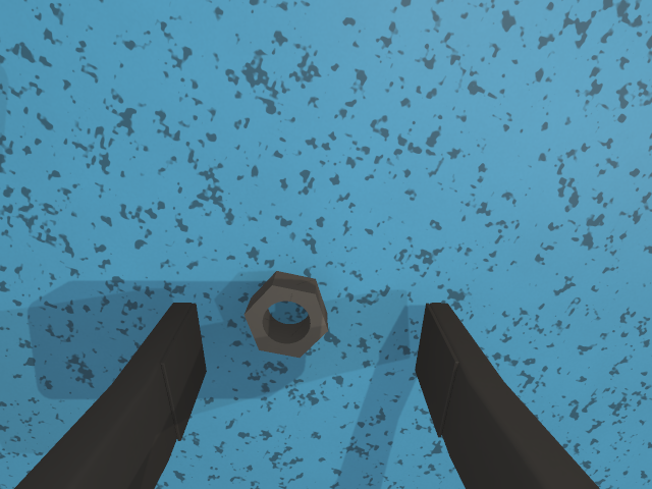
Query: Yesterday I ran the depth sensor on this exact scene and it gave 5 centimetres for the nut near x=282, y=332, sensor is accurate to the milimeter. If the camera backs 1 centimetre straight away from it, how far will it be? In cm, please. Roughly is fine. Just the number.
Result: 6
